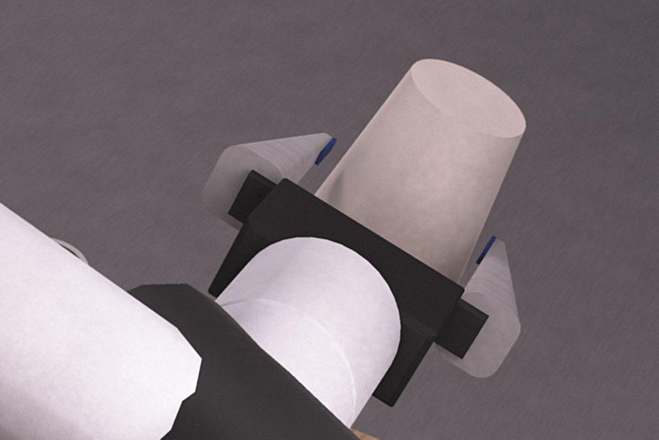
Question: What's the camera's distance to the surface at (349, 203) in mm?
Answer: 994 mm.

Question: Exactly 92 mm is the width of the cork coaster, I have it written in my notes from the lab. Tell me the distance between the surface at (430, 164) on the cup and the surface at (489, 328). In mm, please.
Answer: 96 mm.

